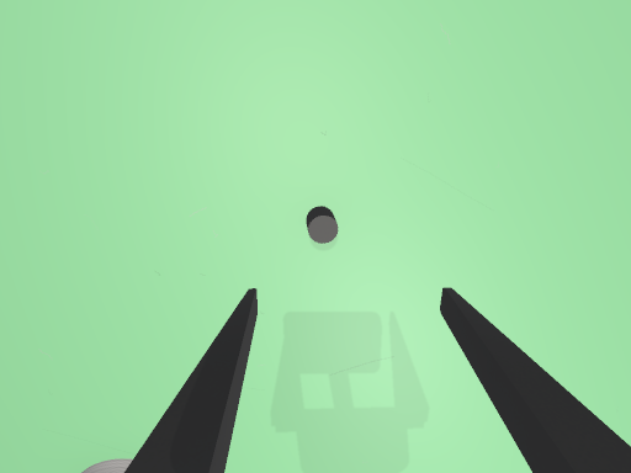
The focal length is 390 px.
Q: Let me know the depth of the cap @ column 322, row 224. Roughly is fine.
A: 25 centimeters.
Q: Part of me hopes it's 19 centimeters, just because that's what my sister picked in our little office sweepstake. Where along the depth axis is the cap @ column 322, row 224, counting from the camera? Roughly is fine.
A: 25 centimeters.
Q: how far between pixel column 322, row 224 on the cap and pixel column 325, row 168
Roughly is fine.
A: 4 centimeters.
